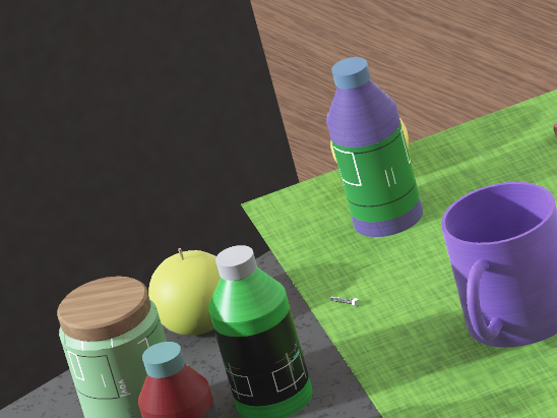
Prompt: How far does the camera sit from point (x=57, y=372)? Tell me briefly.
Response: 3.8 m from the camera.

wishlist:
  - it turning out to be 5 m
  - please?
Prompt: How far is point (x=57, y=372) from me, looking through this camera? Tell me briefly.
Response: Depth: 3.8 m.

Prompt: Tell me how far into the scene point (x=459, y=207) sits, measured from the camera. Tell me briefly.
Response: About 3.2 m from the camera.

